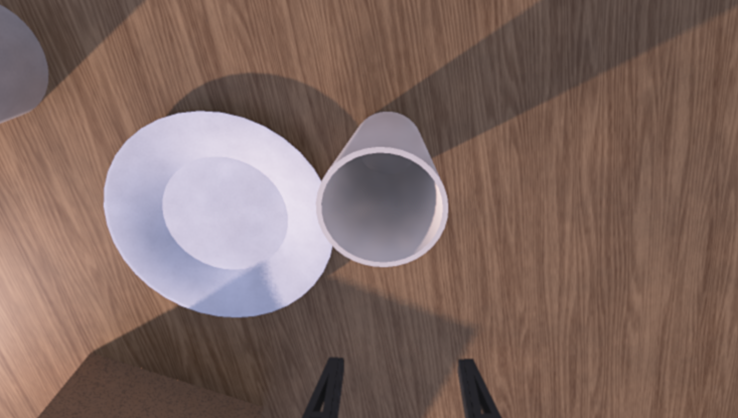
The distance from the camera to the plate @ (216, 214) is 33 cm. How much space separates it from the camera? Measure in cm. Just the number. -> 33
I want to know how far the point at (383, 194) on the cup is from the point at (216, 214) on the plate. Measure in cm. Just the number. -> 11.3
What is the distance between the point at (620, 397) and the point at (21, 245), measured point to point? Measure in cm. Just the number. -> 43.8
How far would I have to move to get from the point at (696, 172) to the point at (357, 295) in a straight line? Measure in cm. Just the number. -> 22.8
